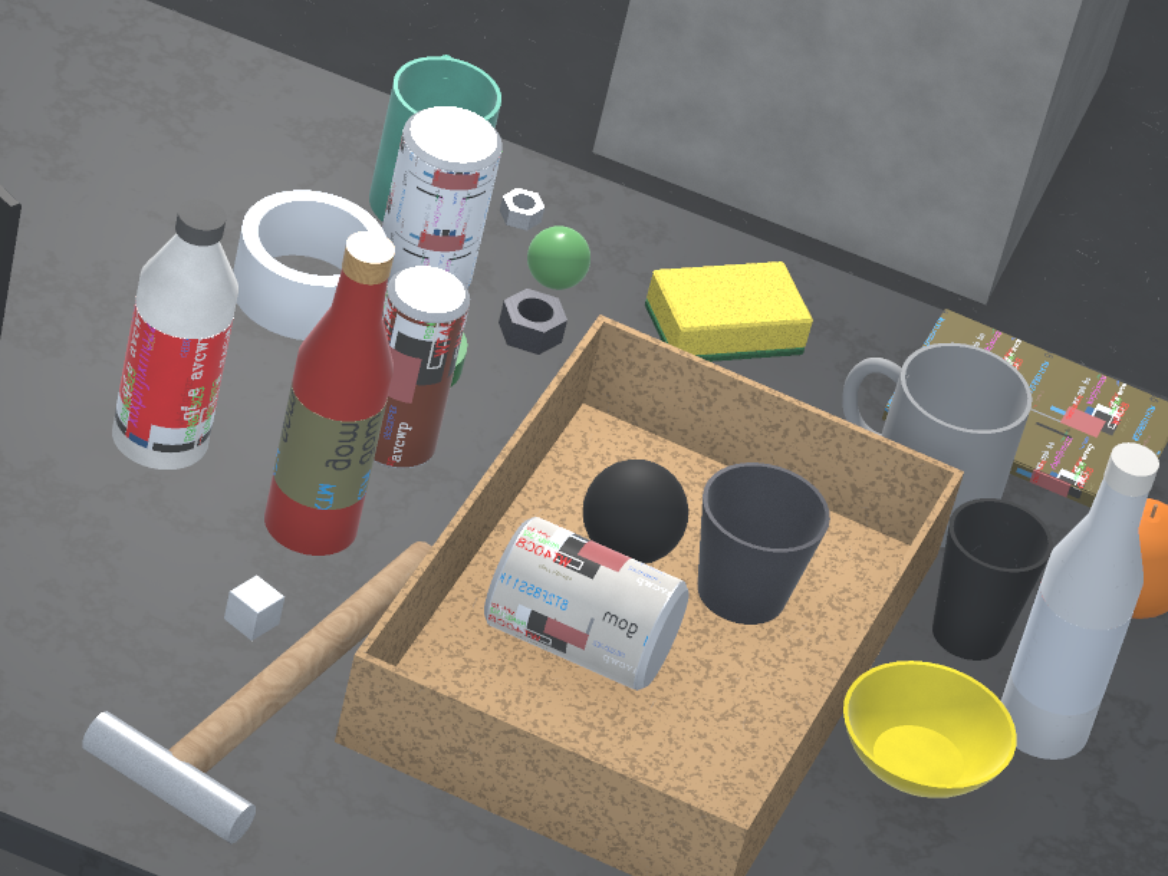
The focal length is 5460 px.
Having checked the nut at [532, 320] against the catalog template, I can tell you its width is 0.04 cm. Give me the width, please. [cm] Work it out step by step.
0.04 cm can't be right, so I'll go by the picture.
Depth ≈ 362.2 cm
Opposite edges: (500, 313), (563, 329)
Apparent size = √((563 - 500)² + (329 - 313)²) = 65 px
Real size = depth · apparent size / focal length = 362.2 · 65 / 5460 = 4.3 cm
